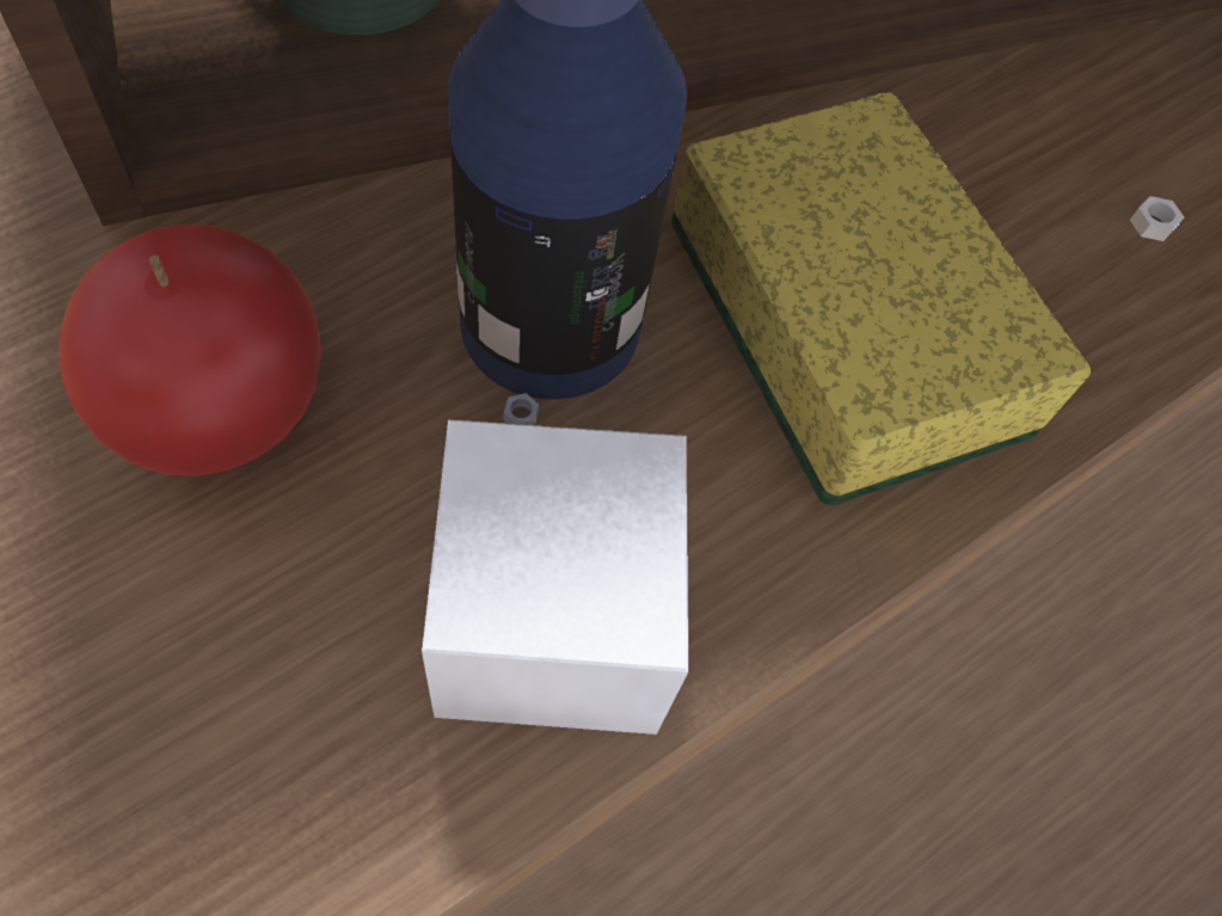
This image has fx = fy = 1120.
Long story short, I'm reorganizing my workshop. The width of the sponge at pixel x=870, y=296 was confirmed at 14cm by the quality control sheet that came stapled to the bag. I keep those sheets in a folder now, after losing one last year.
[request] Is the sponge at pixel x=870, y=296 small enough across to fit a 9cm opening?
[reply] no
